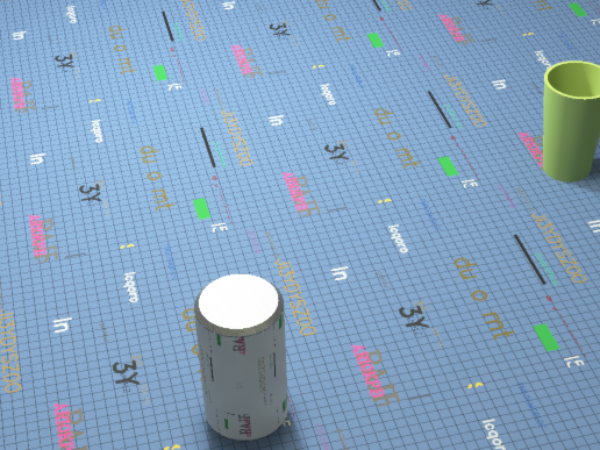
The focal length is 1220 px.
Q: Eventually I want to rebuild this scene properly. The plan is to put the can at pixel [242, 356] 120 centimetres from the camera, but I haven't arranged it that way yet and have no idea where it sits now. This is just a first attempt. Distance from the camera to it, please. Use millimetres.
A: 886 millimetres
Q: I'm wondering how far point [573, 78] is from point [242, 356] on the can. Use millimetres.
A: 483 millimetres
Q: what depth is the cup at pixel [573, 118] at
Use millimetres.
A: 1137 millimetres
